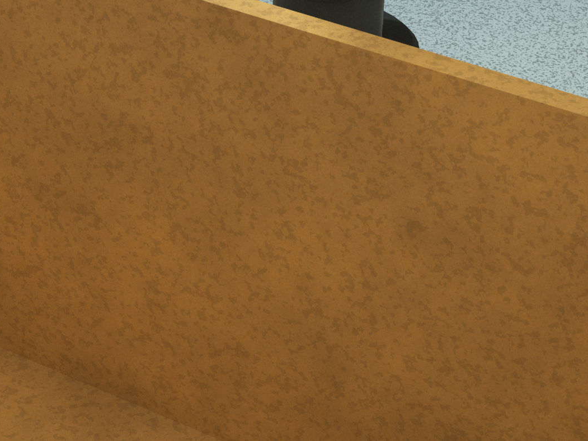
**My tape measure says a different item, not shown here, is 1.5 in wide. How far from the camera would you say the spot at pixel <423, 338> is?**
25 in

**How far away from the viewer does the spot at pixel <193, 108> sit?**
25 in

